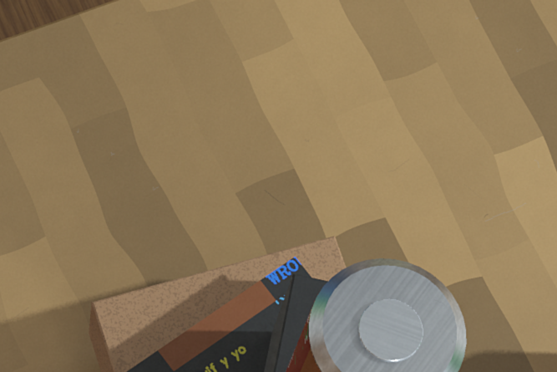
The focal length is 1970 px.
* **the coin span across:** 2.1 centimeters
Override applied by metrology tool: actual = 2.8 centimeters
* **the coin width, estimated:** 2.8 centimeters
